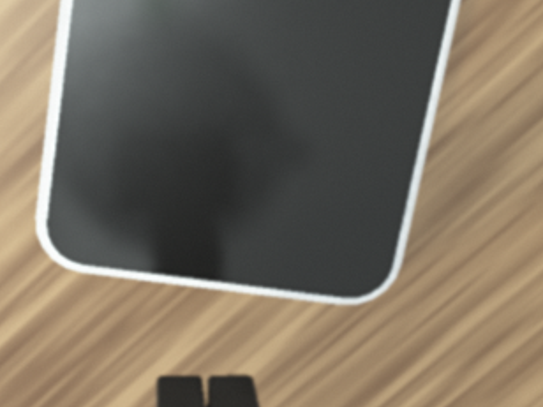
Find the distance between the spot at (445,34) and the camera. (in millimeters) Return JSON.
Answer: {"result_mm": 158}
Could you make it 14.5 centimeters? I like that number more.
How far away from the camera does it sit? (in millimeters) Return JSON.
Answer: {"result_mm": 158}
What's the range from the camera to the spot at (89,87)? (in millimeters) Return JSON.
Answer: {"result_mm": 151}
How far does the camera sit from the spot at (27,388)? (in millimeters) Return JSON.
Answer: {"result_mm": 179}
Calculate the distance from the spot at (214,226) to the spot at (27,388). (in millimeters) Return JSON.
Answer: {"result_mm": 55}
